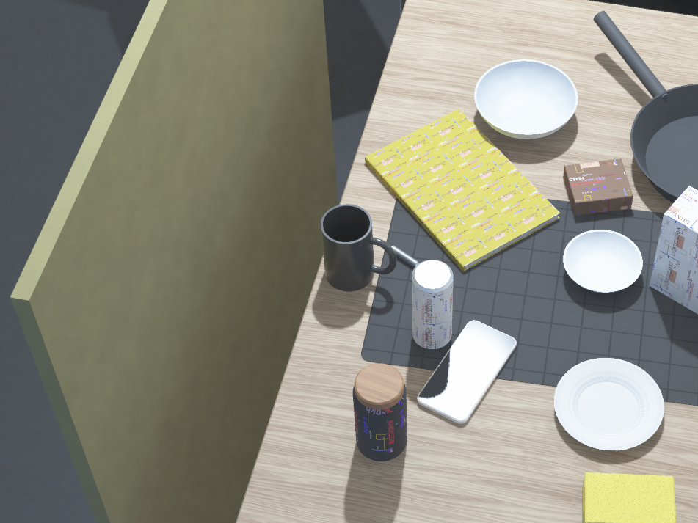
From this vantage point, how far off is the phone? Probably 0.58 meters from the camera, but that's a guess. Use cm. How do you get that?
True size ≈ 7.4 cm
Opposite edges: (444, 356), (489, 386)
Apparent size = sqrt((489 - 444)^2 + (386 - 356)^2) = 54 px
Focal length ≈ 1490 px
Depth = focal length * true size / apparent size = 1490 * 7.4 / 54 = 204.2 cm
